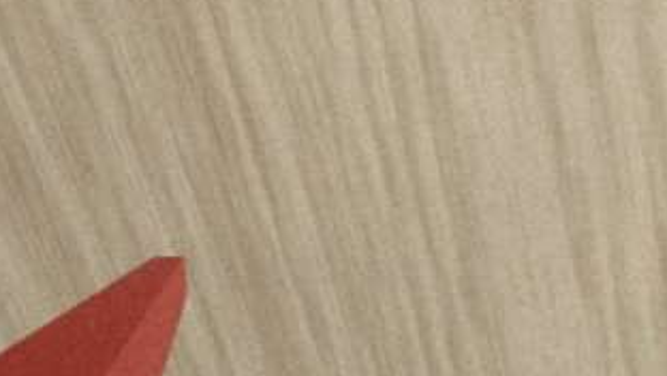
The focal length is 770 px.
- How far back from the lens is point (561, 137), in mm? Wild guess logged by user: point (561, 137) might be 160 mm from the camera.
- 256 mm
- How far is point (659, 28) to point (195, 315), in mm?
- 190 mm
